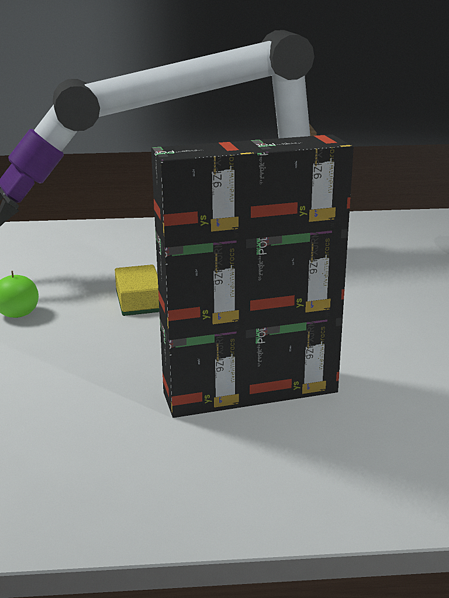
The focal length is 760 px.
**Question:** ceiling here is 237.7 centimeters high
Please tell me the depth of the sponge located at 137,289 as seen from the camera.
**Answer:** Approximately 111.5 centimeters.

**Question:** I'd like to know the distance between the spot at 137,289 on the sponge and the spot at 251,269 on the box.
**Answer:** Estimated: 32.7 centimeters.

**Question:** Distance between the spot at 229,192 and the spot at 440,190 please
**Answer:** It comes to 393.7 centimeters.

